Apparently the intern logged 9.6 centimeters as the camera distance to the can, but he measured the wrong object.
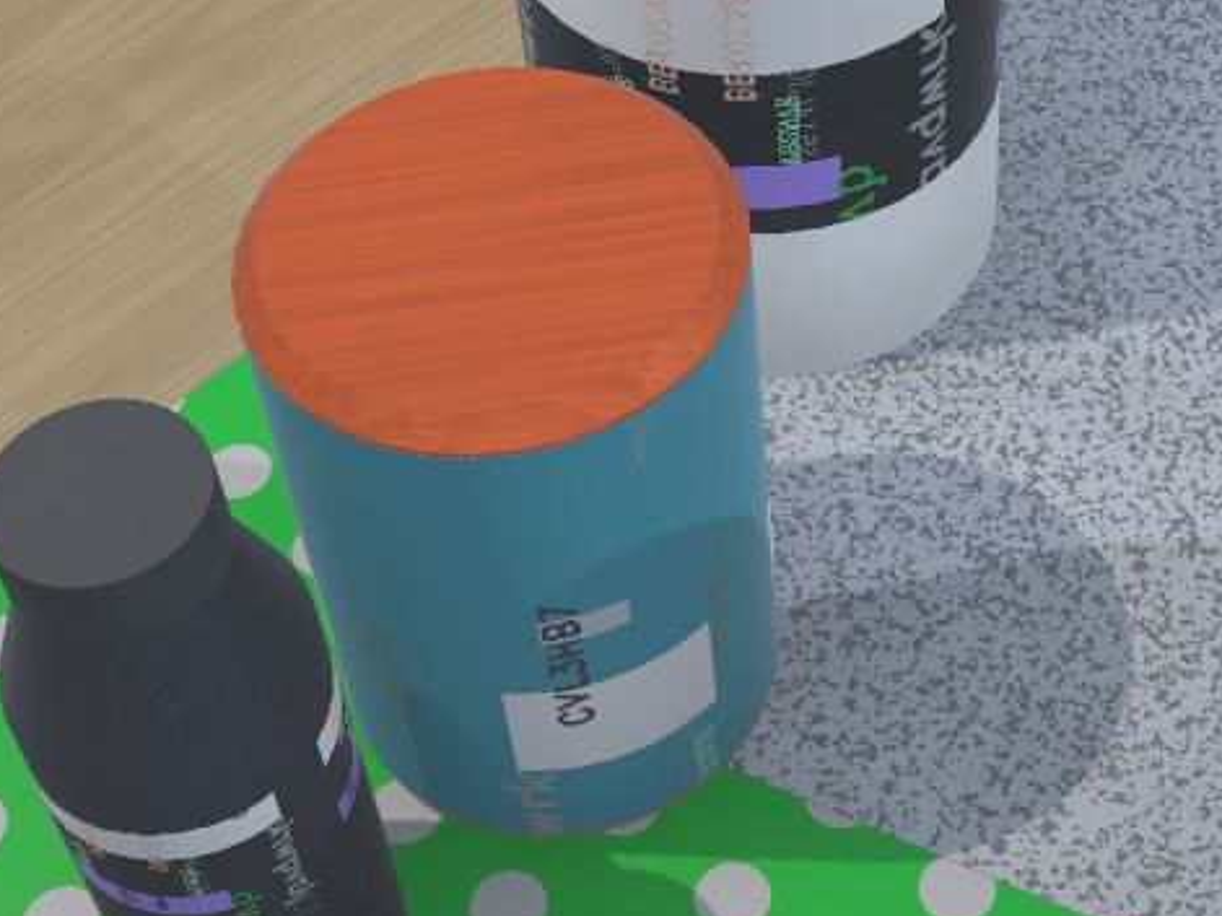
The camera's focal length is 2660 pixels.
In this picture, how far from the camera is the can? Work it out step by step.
True size ≈ 7.1 cm
Endpoints: (281, 469), (765, 435)
Size in the image = √((765 − 281)² + (469 − 435)²) = 485 px
Depth = focal length × true size ÷ size in the image = 2660 × 7.1 ÷ 485 = 38.9 cm
